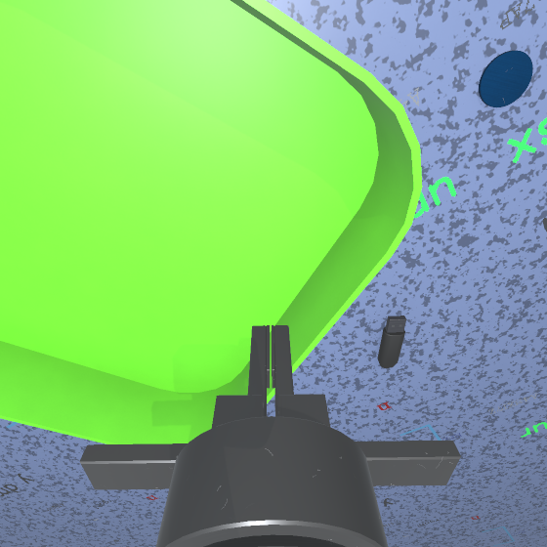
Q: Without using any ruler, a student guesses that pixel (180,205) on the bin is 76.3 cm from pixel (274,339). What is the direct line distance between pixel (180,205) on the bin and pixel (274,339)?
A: 9.6 cm.
